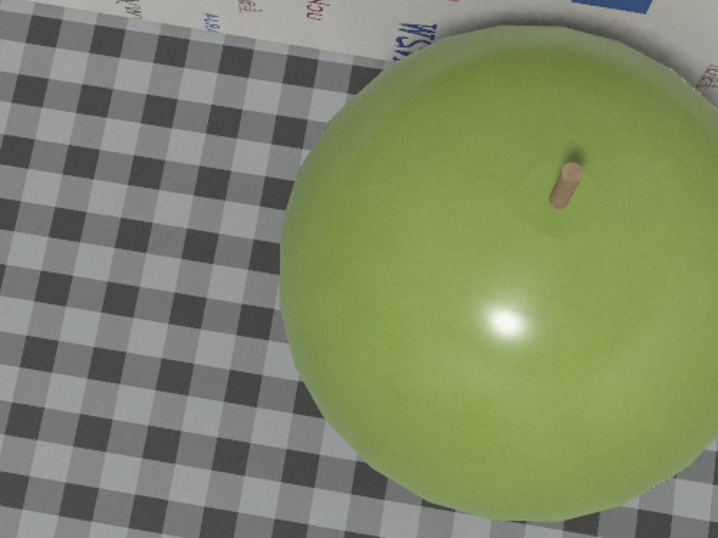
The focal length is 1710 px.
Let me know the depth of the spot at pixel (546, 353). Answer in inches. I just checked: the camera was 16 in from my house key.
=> Looks like 8.4 in.
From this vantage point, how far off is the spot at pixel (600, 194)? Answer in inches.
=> Approximately 8.5 in.
